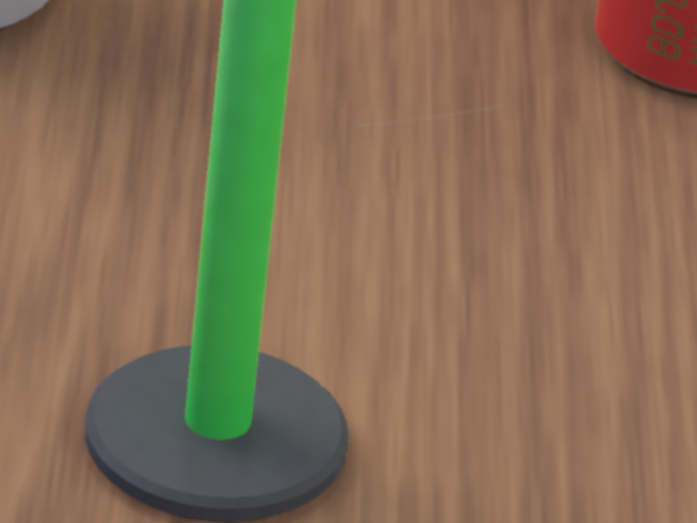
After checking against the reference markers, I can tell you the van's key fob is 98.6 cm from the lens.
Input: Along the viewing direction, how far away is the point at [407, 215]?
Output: approximately 101.9 cm
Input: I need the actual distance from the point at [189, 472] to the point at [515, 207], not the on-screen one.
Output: approximately 16.8 cm
